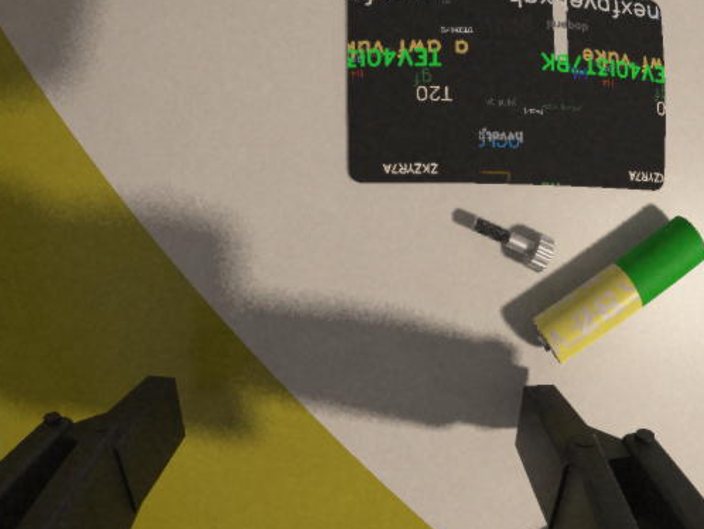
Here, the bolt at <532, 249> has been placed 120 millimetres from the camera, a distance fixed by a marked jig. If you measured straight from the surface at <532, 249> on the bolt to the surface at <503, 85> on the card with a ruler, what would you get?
It comes to 44 millimetres.
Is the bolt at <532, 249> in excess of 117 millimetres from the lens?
Yes.
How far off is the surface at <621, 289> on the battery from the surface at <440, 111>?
Straight line: 66 millimetres.
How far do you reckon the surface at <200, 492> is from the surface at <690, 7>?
228 millimetres
